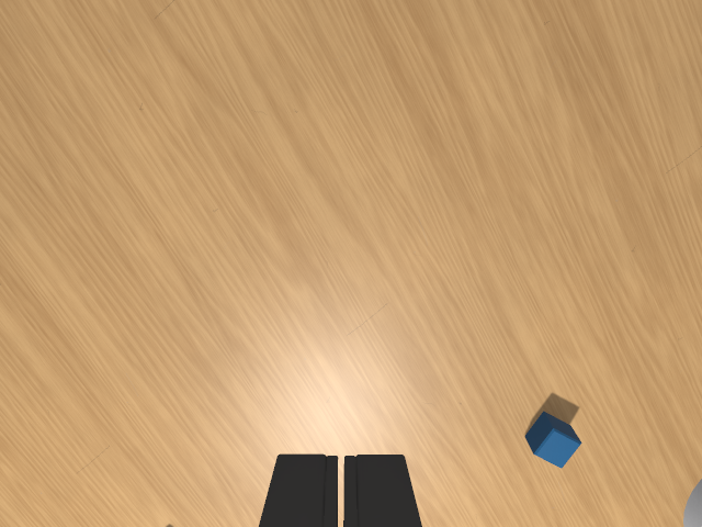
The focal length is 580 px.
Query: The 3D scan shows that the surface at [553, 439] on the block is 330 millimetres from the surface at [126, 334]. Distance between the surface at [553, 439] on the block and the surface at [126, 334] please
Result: 330 millimetres
